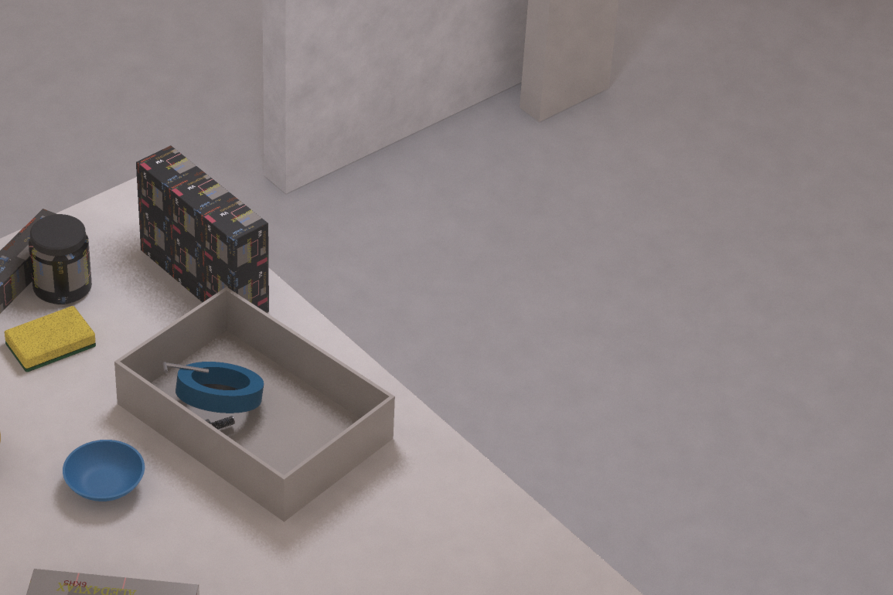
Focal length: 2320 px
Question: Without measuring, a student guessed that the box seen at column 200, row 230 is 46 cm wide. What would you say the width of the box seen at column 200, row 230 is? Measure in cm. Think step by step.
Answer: Depth ≈ 312.3 cm
Edges: (137, 184), (268, 289)
Span in the image = √((268 − 137)² + (289 − 184)²) = 168 px
Physical span = depth × span in the image ÷ focal length = 312.3 × 168 ÷ 2320 = 22.6 cm
